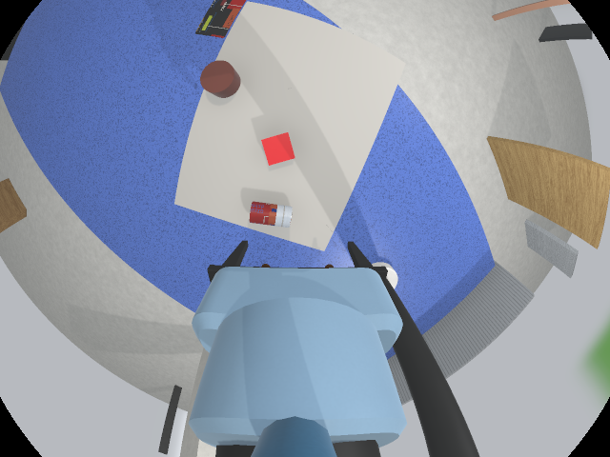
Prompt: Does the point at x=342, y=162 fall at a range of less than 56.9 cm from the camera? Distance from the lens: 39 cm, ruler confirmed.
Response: Yes.

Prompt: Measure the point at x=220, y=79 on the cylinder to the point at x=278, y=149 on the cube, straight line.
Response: 15.2 cm.

